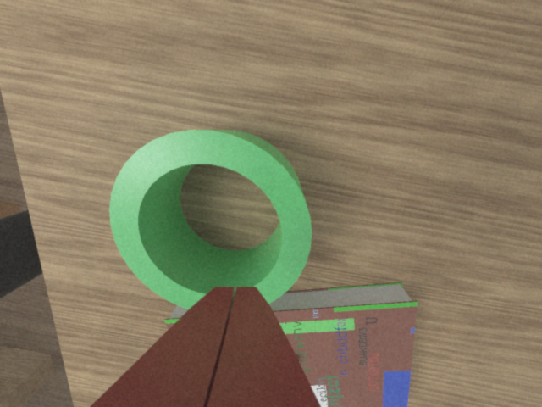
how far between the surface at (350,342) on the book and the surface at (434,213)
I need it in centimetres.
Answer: Just about 11.6cm.
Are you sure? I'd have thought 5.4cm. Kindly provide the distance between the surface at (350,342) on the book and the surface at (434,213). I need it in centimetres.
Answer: Roughly 11.6cm.
